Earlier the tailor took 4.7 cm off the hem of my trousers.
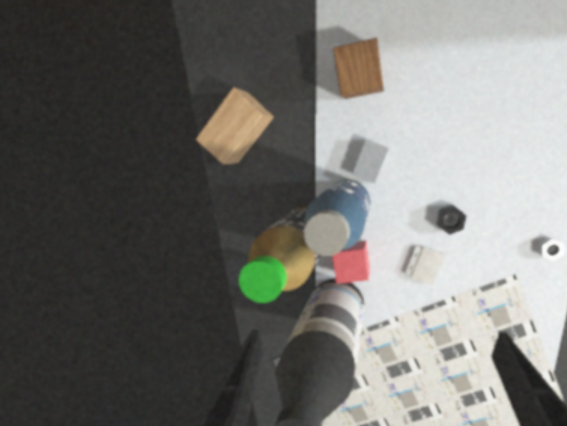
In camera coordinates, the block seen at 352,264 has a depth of 34.8 cm.
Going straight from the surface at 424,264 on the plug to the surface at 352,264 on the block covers 7.9 cm.
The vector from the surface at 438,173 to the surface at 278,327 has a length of 25.2 cm.
